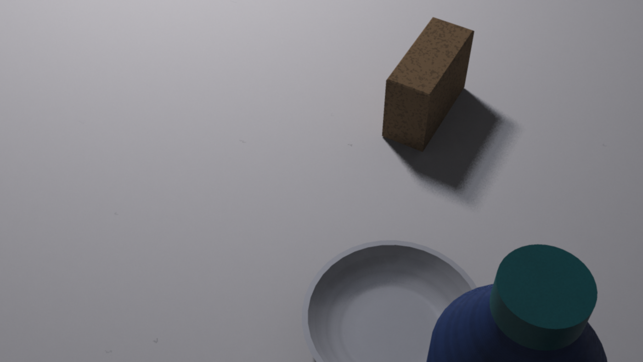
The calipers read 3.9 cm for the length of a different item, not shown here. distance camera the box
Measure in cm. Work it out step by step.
Actual size ≈ 7.9 cm
Edges: (389, 139), (461, 26)
Size in the image = sqrt((461 - 389)^2 + (139 - 26)^2) = 134 px
Focal length ≈ 810 px
Depth = focal length * actual size / size in the image = 810 * 7.9 / 134 = 47.8 cm
